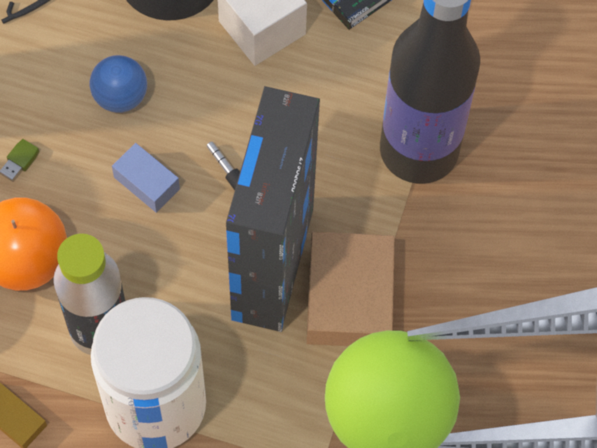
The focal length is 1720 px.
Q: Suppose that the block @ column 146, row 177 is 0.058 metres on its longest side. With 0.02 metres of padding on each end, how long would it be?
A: 0.098 metres.
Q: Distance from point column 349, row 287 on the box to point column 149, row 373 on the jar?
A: 0.235 metres.
